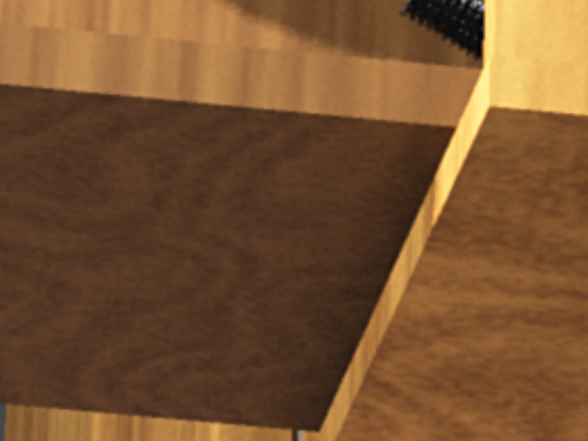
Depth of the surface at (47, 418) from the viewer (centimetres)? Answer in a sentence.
The camera is separated from the surface at (47, 418) by 124.1 centimeters.
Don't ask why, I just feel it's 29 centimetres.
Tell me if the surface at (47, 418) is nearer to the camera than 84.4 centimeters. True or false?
false
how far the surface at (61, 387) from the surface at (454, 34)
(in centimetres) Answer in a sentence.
A string stretched from the surface at (61, 387) to the surface at (454, 34) would measure 7.4 centimeters.
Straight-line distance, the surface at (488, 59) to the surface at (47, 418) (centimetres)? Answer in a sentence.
In the real scene, the surface at (488, 59) and the surface at (47, 418) are separated by 35.4 centimeters, point to point.
